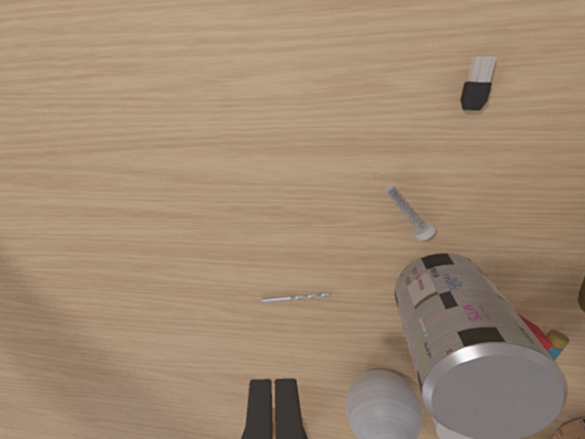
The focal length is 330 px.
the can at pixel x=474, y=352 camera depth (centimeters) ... 18.3
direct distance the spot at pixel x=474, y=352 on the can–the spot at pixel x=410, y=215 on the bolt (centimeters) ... 10.7
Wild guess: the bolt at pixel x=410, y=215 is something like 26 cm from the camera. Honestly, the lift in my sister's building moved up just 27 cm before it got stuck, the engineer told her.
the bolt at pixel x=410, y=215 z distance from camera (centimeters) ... 25.9
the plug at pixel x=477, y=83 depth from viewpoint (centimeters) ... 22
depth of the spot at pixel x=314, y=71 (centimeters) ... 23.8
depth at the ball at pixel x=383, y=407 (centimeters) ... 28.1
